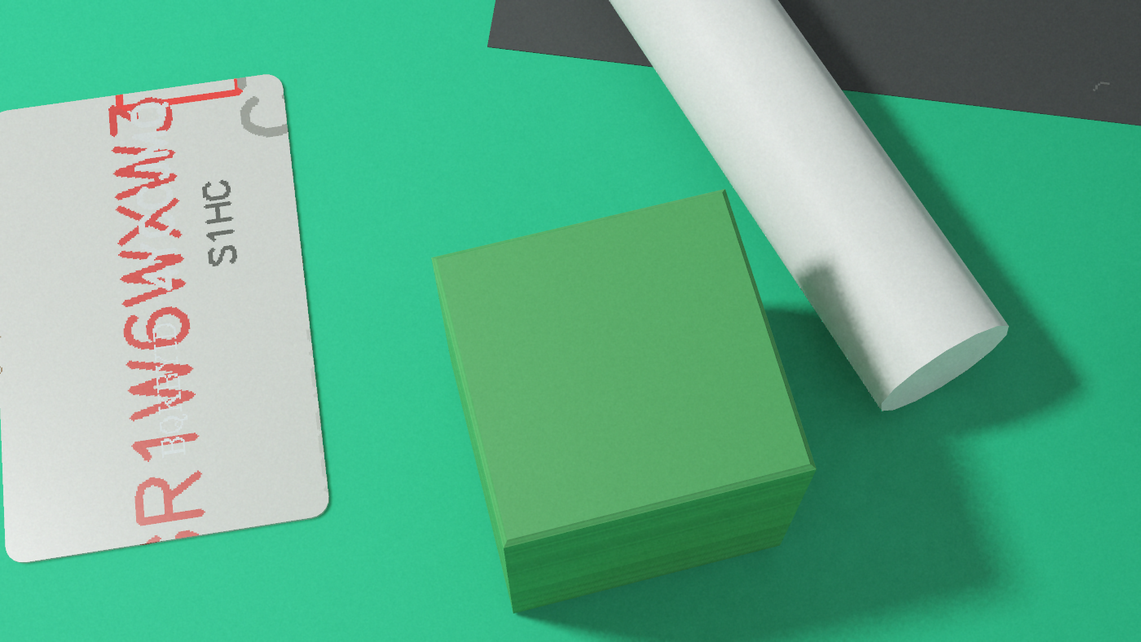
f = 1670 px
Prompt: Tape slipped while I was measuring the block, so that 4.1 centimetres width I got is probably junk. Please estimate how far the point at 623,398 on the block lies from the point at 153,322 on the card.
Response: about 9.7 centimetres

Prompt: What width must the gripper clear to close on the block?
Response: about 4.6 centimetres

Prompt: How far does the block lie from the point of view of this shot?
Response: about 23.9 centimetres

